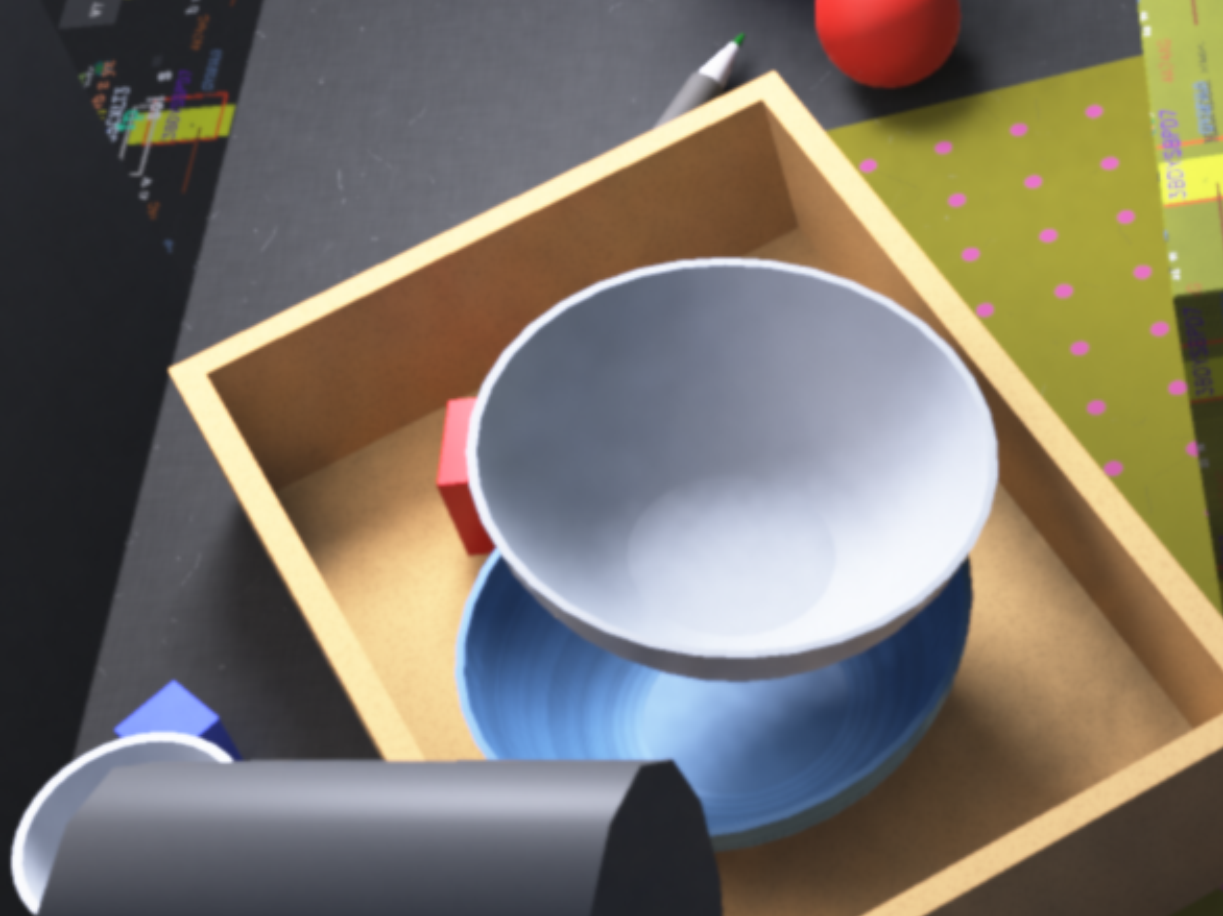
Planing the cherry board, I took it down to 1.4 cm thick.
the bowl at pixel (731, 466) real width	17.8 cm
